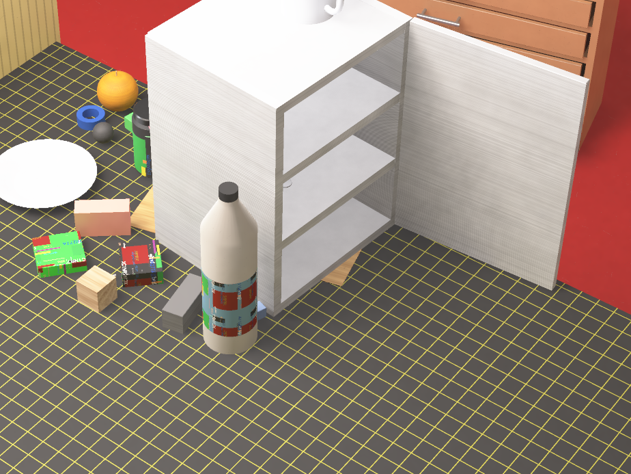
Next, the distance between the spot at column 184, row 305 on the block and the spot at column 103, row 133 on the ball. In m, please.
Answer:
0.49 m
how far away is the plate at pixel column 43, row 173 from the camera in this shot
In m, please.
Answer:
2.94 m
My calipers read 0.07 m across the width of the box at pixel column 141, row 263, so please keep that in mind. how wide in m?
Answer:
0.07 m
